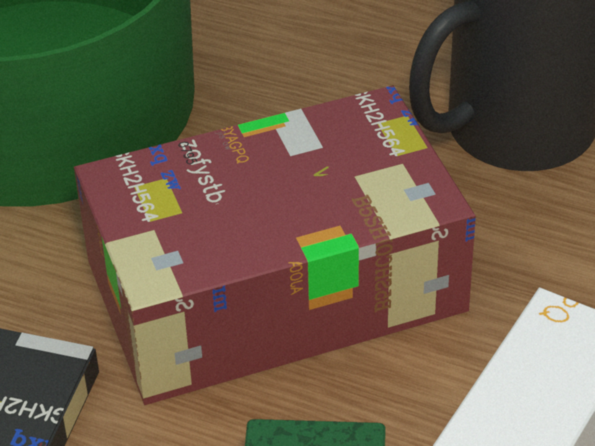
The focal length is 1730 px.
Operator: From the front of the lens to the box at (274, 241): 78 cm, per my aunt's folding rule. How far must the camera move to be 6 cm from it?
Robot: 72 cm
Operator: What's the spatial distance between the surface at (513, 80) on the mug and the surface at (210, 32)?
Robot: 20.8 cm
